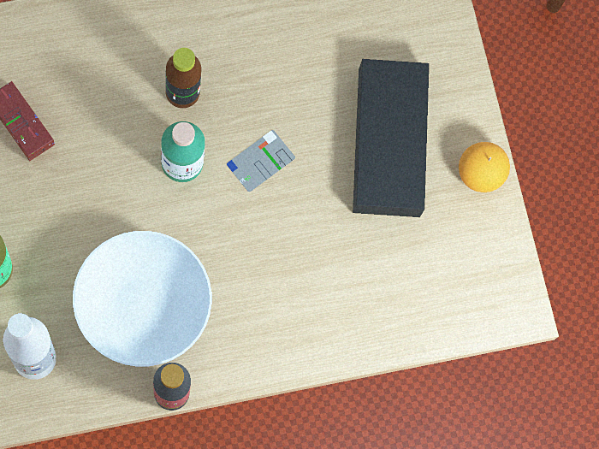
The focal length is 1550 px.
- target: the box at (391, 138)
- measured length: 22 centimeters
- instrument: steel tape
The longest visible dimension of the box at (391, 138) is 22 centimeters.
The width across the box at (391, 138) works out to 10 centimeters.
